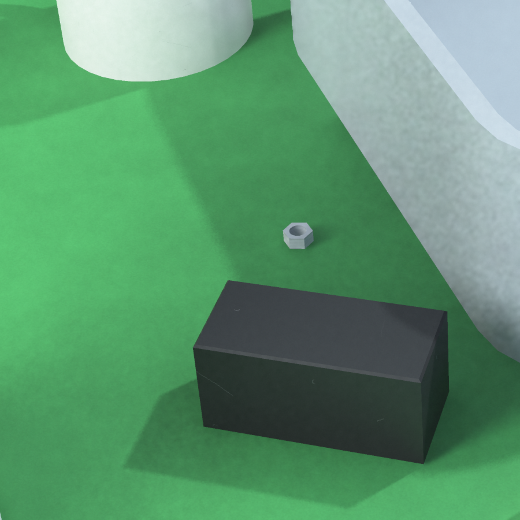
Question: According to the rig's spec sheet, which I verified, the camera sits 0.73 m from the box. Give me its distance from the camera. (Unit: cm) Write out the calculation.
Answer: Depth = 73.0 cm (your figure)
Answer: 73.0 cm
